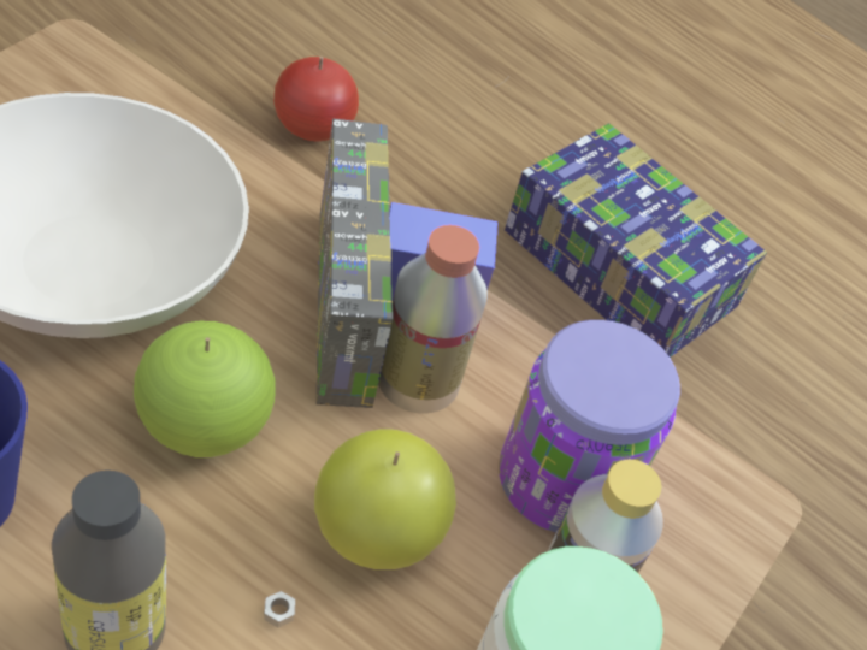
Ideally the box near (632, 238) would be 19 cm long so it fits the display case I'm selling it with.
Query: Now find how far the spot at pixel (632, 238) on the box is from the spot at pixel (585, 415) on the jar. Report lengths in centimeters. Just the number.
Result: 21.3
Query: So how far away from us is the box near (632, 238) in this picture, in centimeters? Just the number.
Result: 86.8
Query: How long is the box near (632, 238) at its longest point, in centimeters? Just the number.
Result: 17.3
